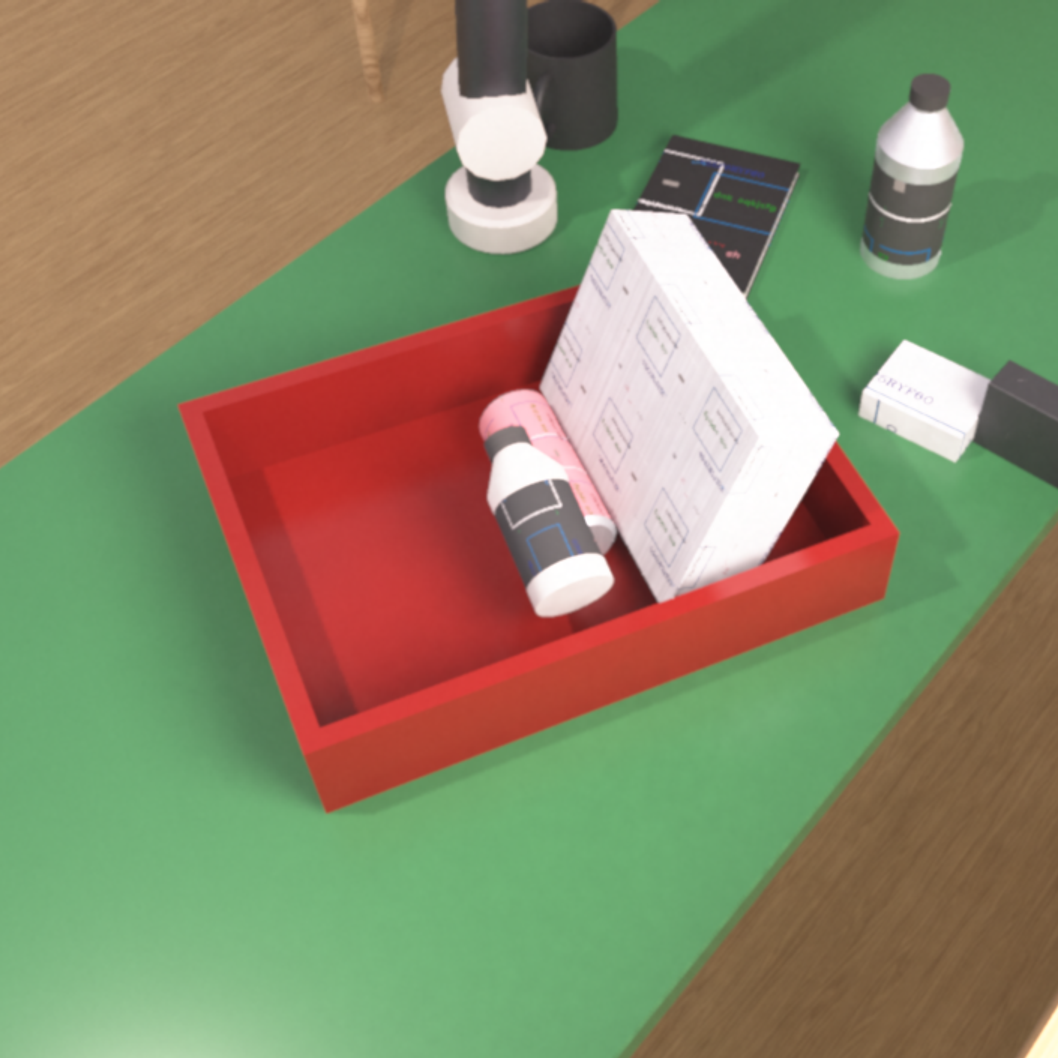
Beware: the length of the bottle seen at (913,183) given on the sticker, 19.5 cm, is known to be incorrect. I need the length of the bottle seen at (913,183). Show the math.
Distance: about 114.9 cm
Endpoints: (897, 278), (931, 74)
Size in the image = sqrt((931 - 897)^2 + (278 - 74)^2) = 207 px
Focal length: about 1460 px
Physical size = distance * size in the image / focal length = 114.9 * 207 / 1460 = 16.3 cm
